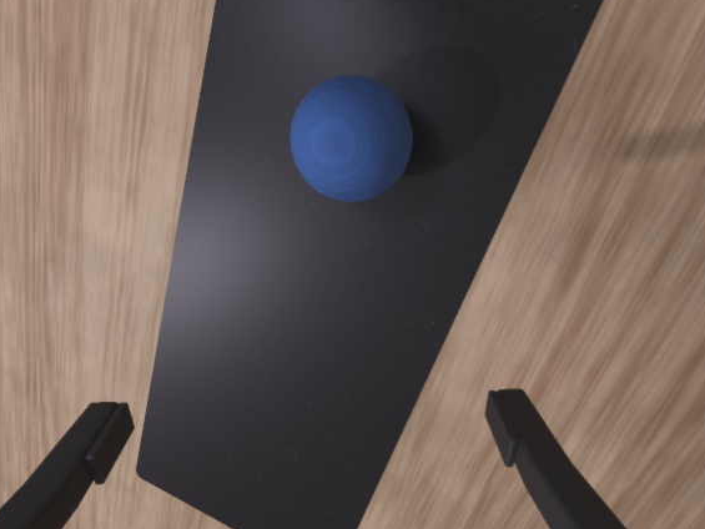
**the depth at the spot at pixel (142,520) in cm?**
roughly 45 cm

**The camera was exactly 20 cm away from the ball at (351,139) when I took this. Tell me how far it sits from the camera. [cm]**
20 cm

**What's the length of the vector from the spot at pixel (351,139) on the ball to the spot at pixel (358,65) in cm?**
roughly 7.9 cm

